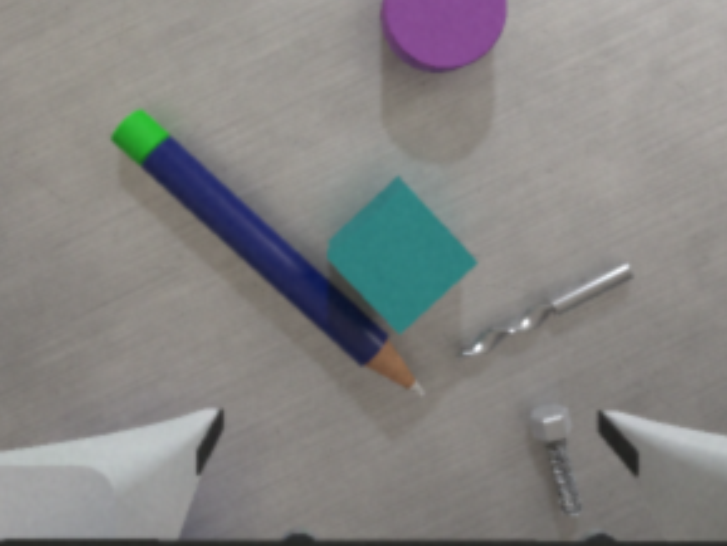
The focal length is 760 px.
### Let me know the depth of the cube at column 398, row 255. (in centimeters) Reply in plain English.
That's 23.8 cm.

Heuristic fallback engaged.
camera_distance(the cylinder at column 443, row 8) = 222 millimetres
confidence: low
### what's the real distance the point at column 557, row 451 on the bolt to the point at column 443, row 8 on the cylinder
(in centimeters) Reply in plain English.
Close to 15.9 cm.

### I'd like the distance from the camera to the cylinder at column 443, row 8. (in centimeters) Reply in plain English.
Around 23.2 cm.

